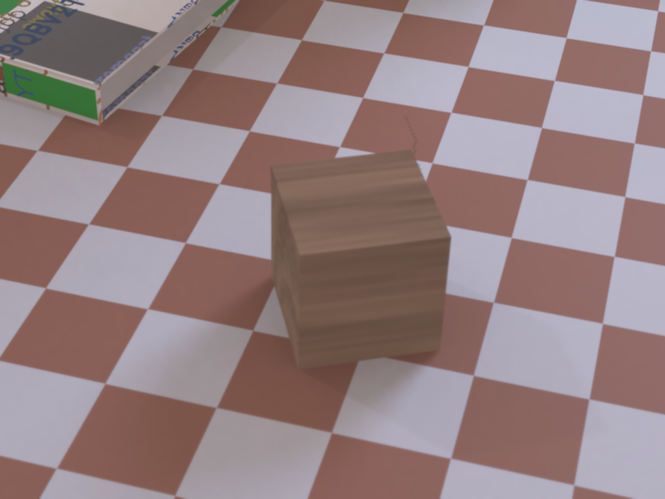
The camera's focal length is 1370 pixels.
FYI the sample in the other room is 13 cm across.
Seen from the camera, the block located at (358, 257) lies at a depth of 27.5 cm.
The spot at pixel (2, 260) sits 31.6 cm from the camera.
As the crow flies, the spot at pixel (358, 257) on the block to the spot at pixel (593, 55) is 14.9 cm.
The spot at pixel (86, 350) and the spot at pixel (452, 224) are 9.4 cm apart.
